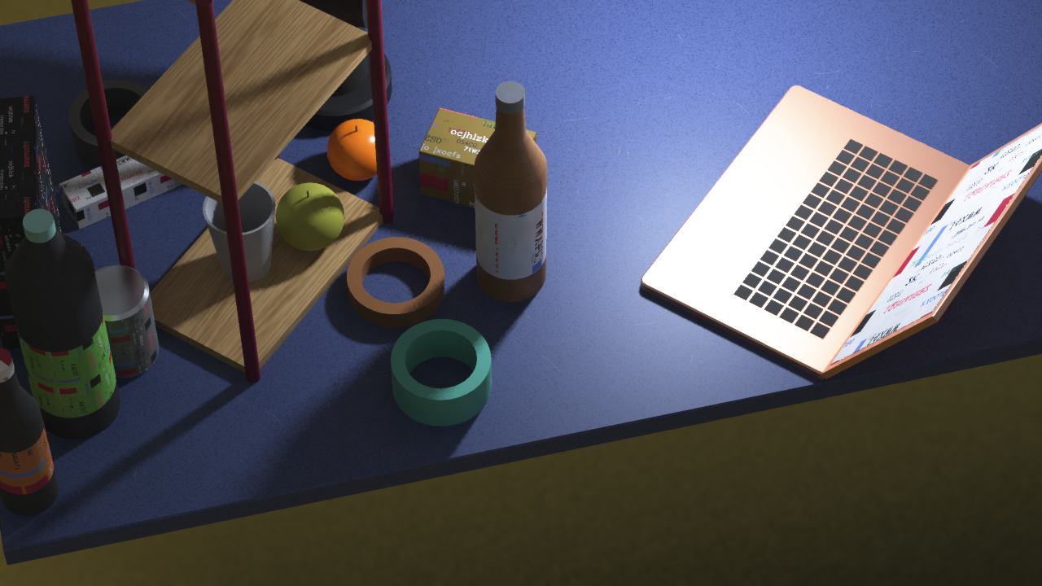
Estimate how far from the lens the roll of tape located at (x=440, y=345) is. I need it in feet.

~9.8 feet

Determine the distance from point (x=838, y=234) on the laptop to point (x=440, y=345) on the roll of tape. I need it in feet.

~1.5 feet

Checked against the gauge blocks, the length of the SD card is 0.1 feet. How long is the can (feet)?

~0.4 feet

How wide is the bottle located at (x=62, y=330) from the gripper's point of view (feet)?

~0.3 feet

